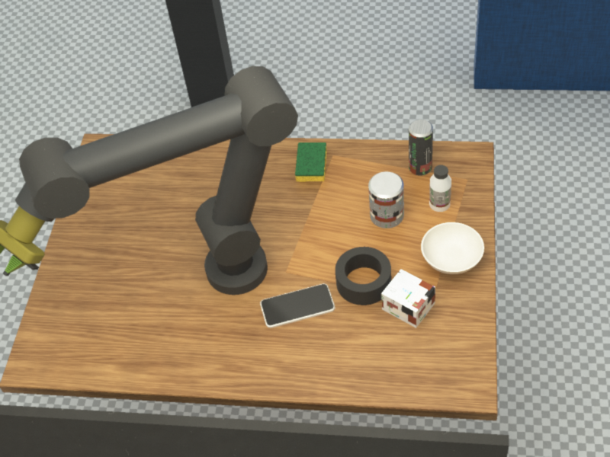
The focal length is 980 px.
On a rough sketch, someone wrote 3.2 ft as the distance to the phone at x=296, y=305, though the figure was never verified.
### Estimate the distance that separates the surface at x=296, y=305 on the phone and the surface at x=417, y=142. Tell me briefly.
Around 1.5 ft, point to point.

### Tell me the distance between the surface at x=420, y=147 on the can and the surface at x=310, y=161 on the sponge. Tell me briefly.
Roughly 0.9 ft.

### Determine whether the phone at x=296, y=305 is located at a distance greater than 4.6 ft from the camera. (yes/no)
Yes

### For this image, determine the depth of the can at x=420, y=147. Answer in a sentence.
It's about 7 ft away.

